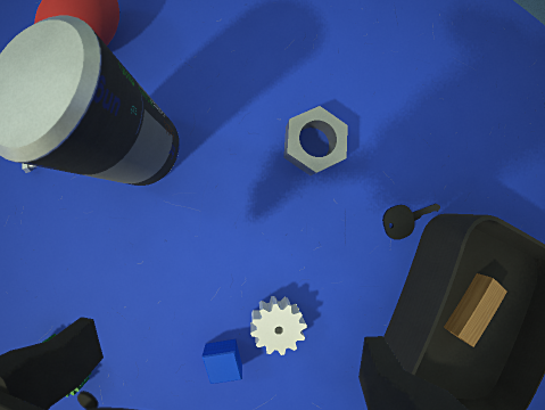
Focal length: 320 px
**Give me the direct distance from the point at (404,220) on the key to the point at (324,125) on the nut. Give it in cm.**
9

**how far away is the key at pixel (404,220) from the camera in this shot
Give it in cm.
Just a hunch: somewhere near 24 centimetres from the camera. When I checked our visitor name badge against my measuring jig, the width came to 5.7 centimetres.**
22.2

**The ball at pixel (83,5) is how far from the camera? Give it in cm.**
15.2

